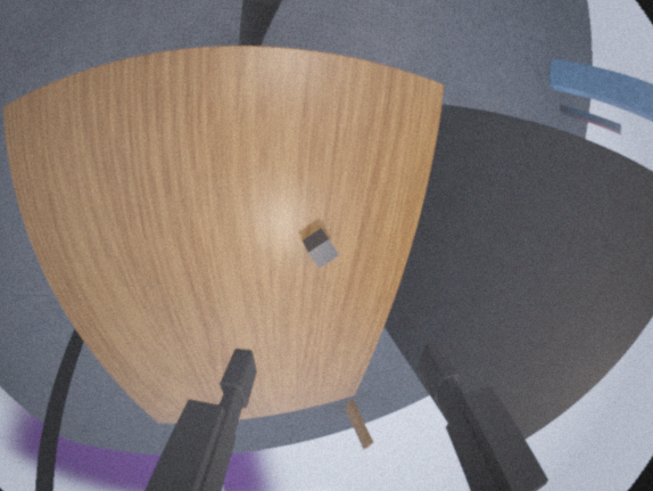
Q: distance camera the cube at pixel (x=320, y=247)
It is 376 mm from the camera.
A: 376 mm
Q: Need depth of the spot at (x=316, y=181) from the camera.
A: 360 mm
